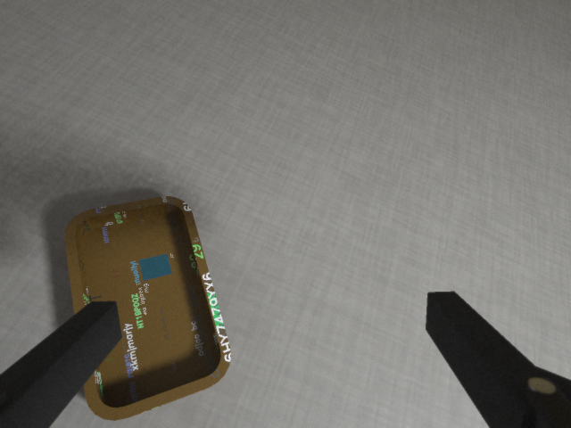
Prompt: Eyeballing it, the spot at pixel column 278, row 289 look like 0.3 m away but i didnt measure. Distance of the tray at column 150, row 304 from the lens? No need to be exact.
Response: roughly 0.19 m

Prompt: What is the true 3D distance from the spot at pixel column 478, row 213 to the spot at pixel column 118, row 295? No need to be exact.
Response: roughly 0.25 m

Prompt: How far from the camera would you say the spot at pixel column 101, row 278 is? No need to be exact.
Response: roughly 0.19 m

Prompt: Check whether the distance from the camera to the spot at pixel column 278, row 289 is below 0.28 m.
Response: yes

